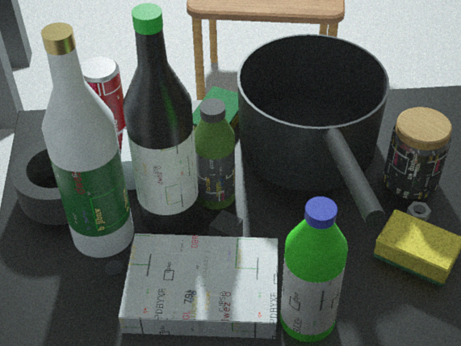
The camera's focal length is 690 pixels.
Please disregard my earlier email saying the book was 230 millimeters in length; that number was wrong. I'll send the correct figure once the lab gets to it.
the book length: 172 millimeters
